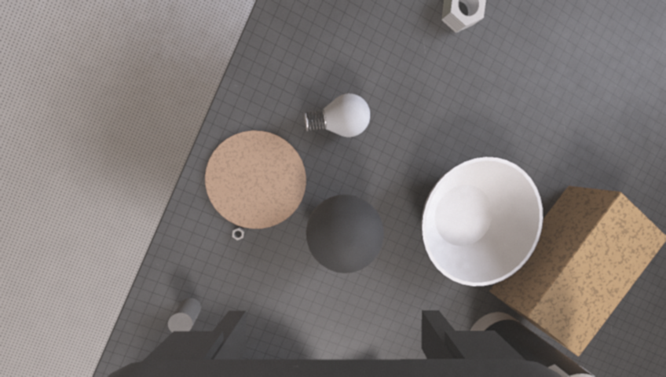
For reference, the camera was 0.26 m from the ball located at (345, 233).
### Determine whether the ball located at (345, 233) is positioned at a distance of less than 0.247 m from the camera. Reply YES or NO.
NO.

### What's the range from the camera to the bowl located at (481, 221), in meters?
0.353 m.

